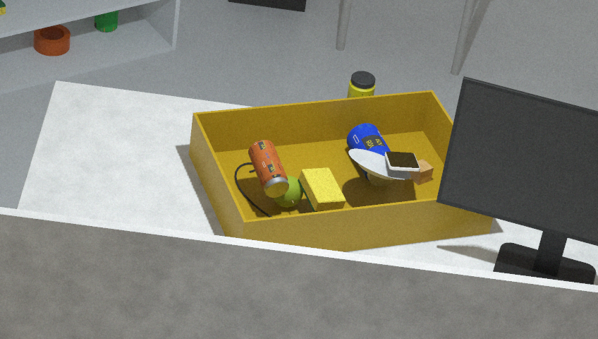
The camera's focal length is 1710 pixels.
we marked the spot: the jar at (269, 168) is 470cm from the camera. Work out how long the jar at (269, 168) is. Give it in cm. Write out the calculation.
Depth: about 470.0 cm (from the question)
Endpoints: (258, 141), (279, 196)
Apparent size = sqrt((279 - 258)^2 + (196 - 141)^2) = 59 px
Real size = depth * apparent size / focal length = 470.0 * 59 / 1710 = 16.2 cm
